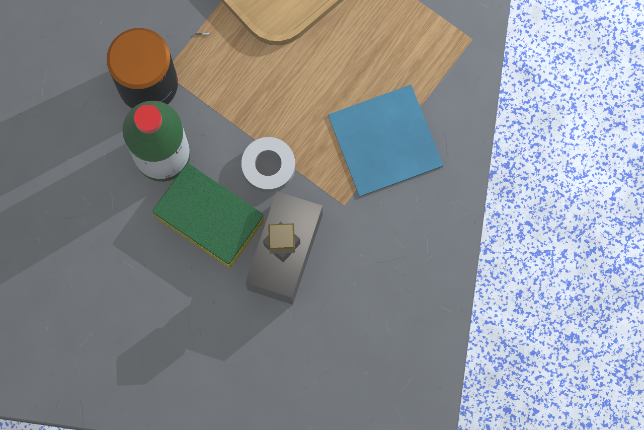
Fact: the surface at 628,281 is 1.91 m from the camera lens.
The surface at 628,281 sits 1.91 m from the camera.
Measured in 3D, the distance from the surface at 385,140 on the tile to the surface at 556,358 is 0.55 m.
